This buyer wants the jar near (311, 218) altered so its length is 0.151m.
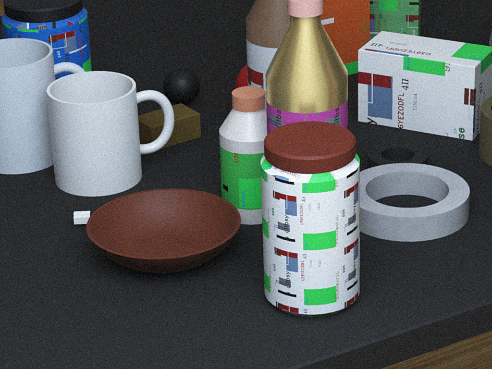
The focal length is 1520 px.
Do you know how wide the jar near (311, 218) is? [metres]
approx. 0.077m
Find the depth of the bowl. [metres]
approx. 1.365m
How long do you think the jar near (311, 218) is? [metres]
approx. 0.157m
